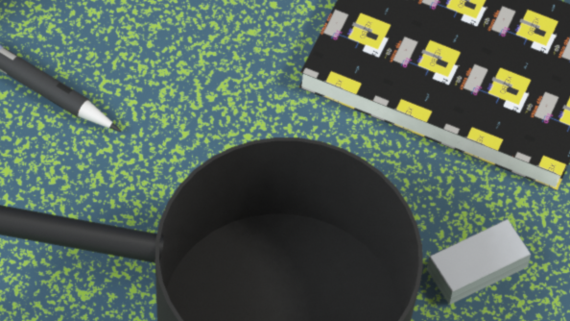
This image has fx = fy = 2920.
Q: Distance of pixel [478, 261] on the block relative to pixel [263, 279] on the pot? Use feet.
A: 0.6 ft
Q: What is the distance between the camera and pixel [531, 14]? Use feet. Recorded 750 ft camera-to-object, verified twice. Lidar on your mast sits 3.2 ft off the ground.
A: I think there's been a mix-up: it looks like 7.9 ft, not 750 ft.
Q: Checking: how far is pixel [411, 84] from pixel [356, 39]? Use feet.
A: 0.2 ft
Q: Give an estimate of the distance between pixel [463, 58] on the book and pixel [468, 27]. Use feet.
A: 0.1 ft
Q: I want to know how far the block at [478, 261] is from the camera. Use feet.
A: 7.5 ft
